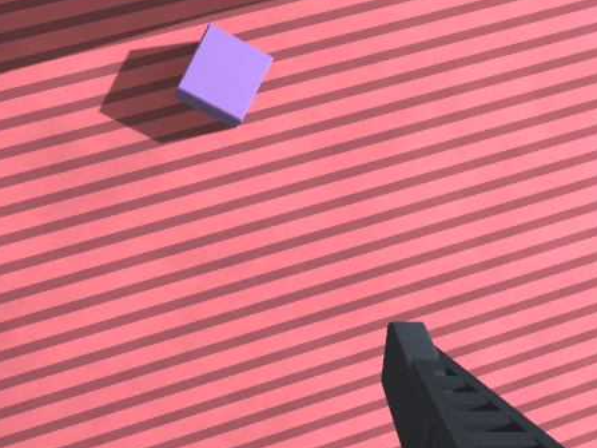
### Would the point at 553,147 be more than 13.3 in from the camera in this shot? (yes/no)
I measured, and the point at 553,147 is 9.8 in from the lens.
No.

